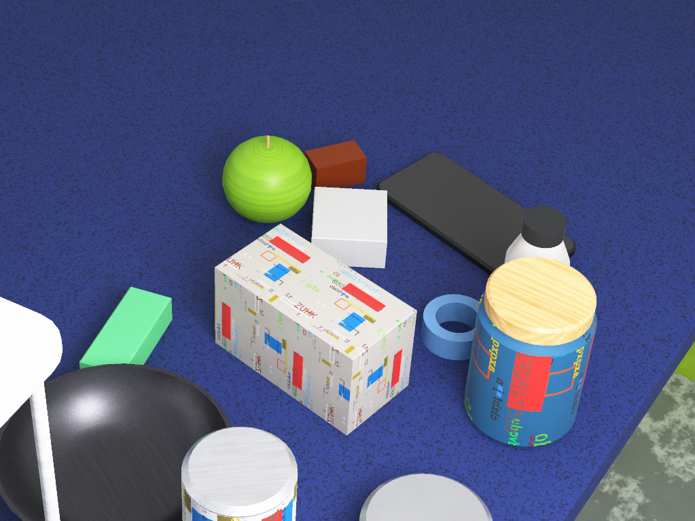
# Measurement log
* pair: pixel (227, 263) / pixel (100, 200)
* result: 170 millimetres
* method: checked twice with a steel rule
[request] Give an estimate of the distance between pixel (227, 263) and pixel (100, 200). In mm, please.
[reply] 170 millimetres
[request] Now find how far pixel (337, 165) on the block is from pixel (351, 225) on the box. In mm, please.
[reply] 65 millimetres
